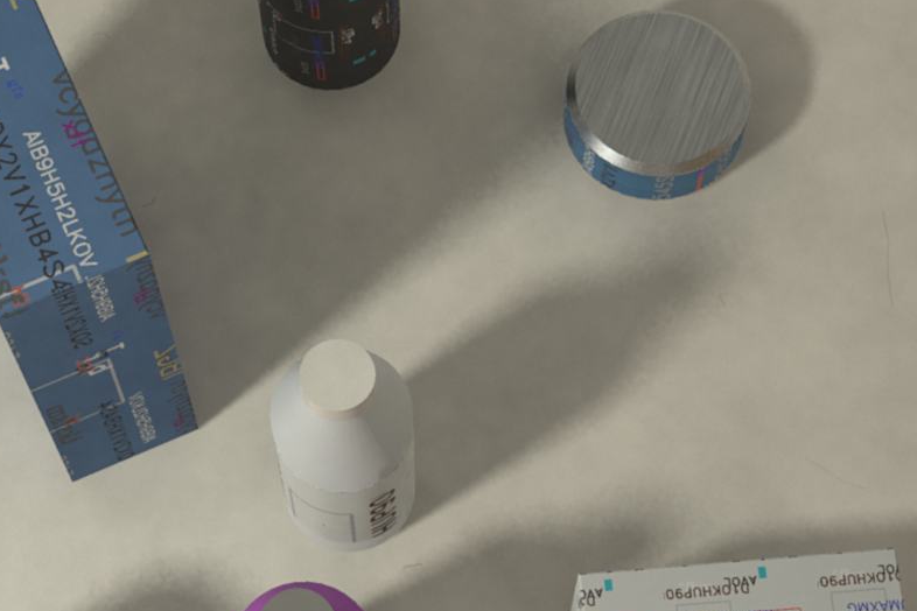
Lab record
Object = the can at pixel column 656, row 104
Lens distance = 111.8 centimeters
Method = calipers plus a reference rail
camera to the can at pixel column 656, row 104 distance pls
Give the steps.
Depth = 111.8 cm (your figure)
So the depth is 111.8 cm.
